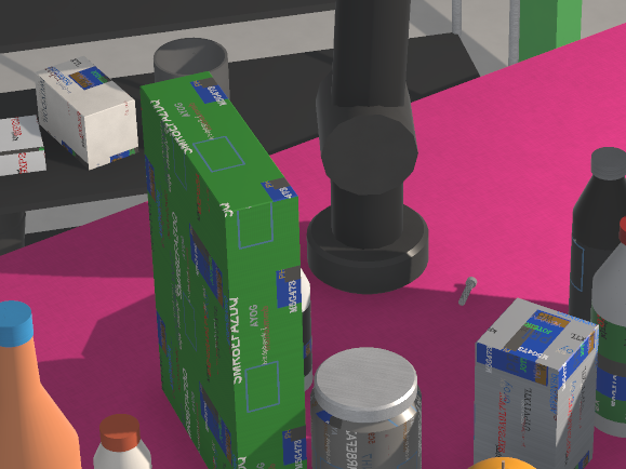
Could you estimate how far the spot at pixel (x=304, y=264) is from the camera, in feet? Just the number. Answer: 7.7
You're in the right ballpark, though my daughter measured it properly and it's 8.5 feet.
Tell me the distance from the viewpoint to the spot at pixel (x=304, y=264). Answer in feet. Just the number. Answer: 8.5
